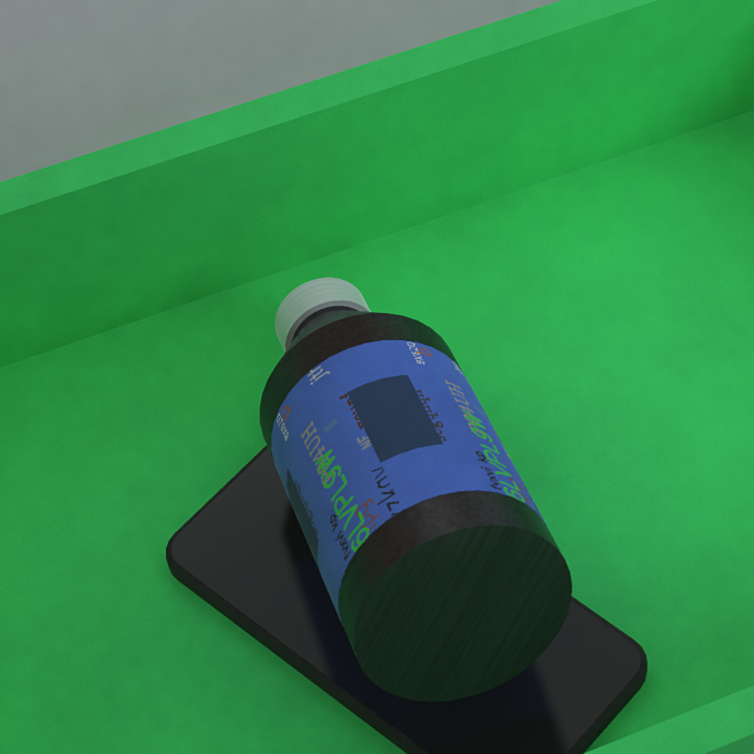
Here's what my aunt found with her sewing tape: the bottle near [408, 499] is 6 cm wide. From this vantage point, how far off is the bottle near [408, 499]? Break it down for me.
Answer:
Physical size = 6.0 cm (from the question)
Edge pixels: (303, 533), (497, 436)
Size in the image = √((497 − 303)² + (533 − 436)²) = 217 px
Focal length ≈ 2360 px
Depth = focal length × physical size ÷ size in the image = 2360 × 6.0 ÷ 217 = 65.3 cm
